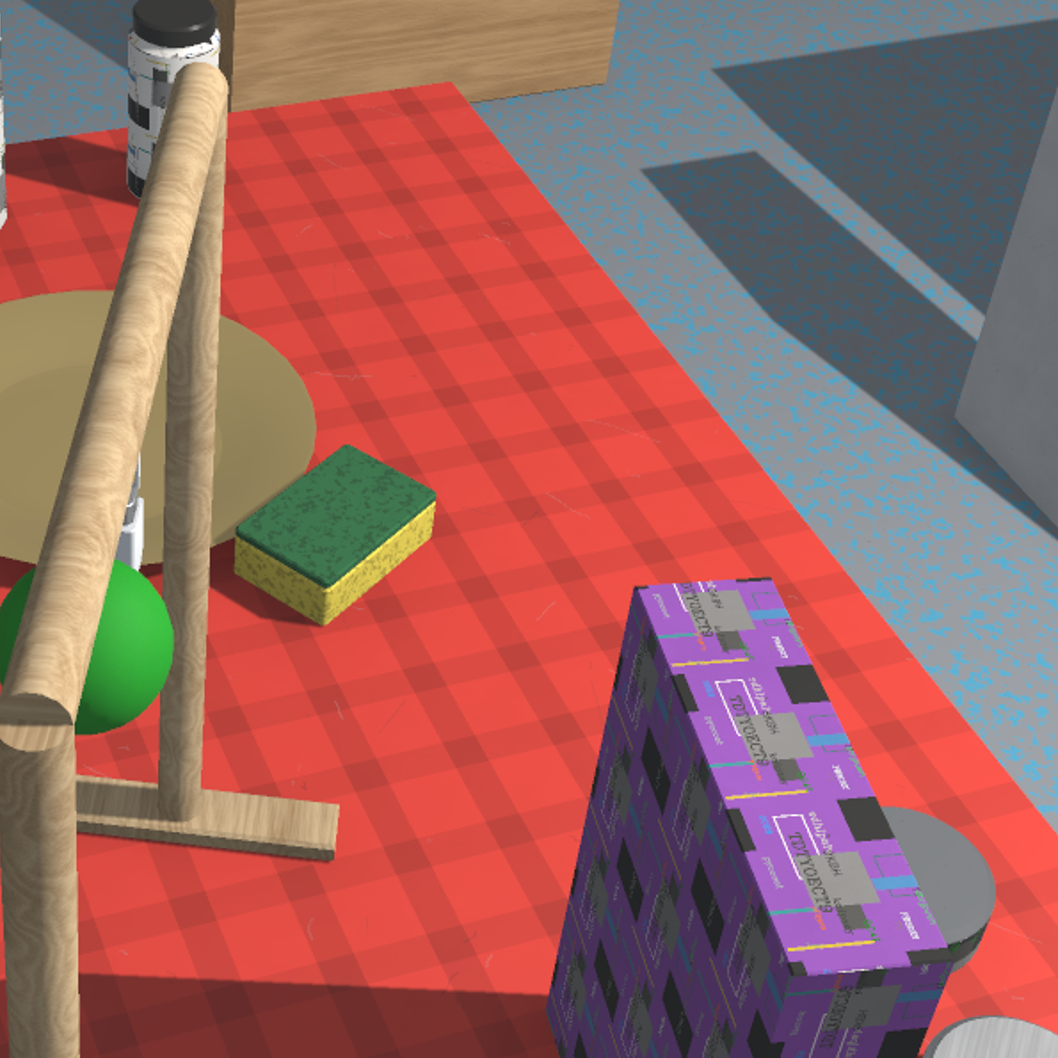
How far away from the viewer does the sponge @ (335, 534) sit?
approximately 1.21m
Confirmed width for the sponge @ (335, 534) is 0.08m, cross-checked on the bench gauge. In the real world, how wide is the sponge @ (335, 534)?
0.08m
